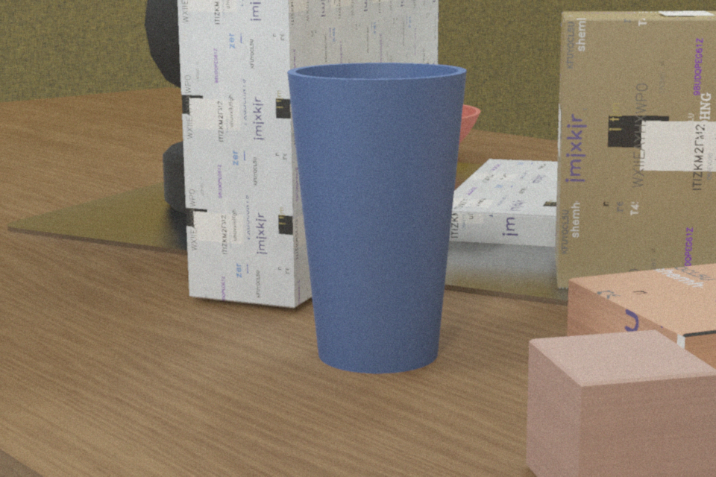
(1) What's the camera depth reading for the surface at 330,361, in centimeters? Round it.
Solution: About 48 cm.
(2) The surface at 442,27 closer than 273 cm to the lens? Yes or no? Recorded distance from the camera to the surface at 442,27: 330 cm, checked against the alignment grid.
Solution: No.
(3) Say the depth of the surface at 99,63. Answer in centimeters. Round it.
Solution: About 300 cm.
